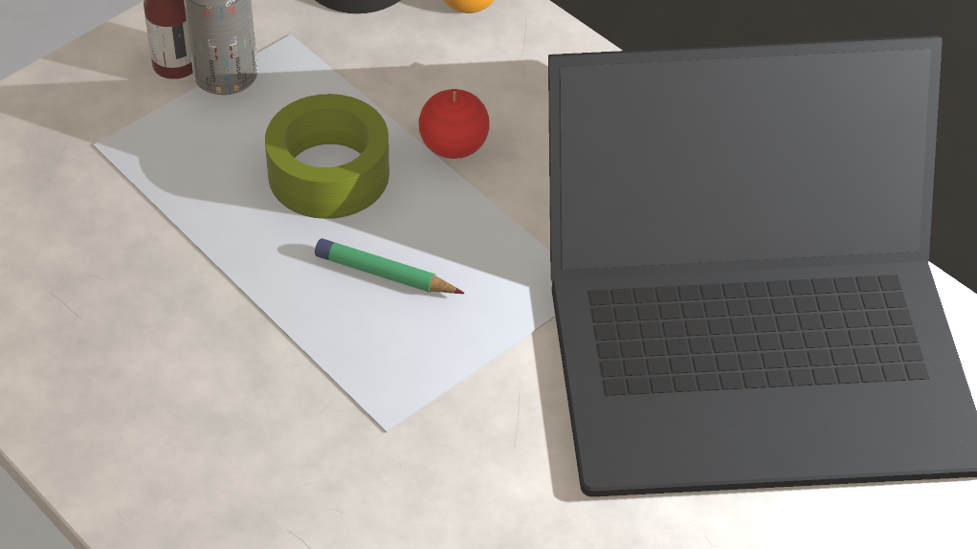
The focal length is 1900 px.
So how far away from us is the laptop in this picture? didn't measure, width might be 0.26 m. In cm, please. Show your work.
Real size ≈ 32.5 cm
Edges: (550, 276), (929, 257)
Apparent size = √((929 - 550)² + (276 - 257)²) = 379 px
Distance from the camera = focal length · real size / apparent size = 1900 · 32.5 / 379 = 162.9 cm
